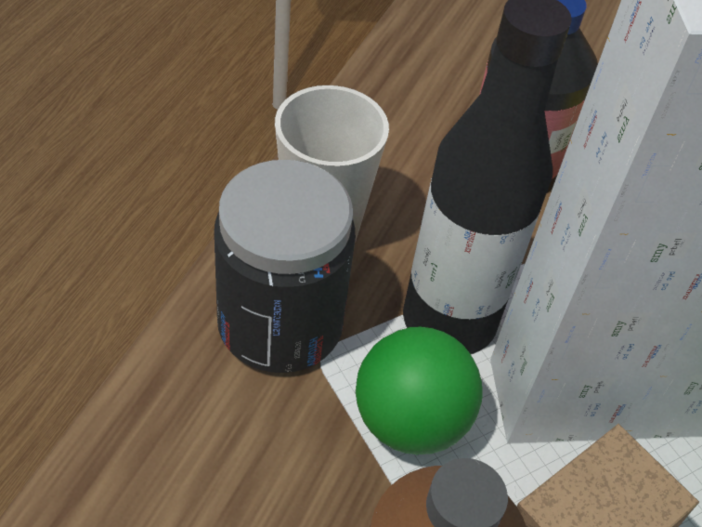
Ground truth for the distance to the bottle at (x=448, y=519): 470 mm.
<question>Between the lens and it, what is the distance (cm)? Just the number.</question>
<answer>47</answer>
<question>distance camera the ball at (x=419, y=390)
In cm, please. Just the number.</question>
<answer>63.5</answer>
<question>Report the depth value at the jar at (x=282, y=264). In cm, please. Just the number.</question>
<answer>62.5</answer>
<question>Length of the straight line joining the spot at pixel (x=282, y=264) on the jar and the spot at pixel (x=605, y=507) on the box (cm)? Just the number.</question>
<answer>24.9</answer>
